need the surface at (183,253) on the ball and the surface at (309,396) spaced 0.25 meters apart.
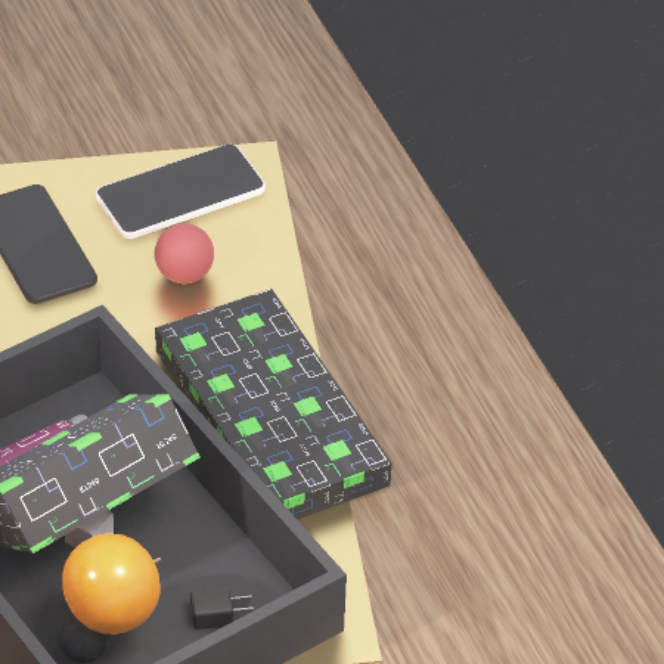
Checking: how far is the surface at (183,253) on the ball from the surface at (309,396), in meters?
approx. 0.2 meters
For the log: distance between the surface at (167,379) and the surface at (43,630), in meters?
approx. 0.26 meters
